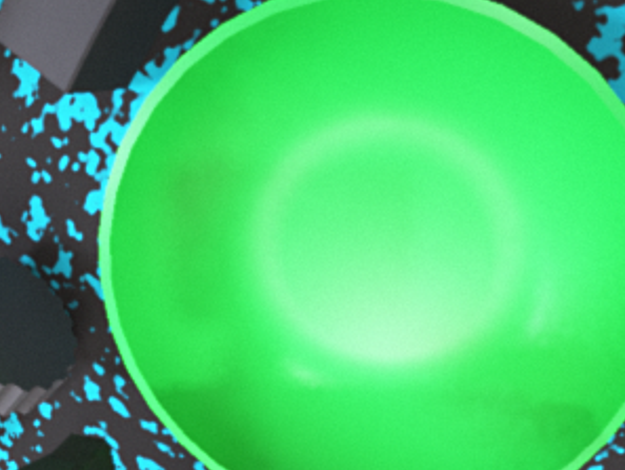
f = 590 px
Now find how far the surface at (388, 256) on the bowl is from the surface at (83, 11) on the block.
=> Approximately 9.9 centimeters
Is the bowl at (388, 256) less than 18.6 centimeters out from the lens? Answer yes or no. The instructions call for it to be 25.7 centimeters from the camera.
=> Yes
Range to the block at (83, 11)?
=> Approximately 12.5 centimeters
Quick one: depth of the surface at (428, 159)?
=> Approximately 14.5 centimeters
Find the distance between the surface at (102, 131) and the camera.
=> Approximately 16.7 centimeters
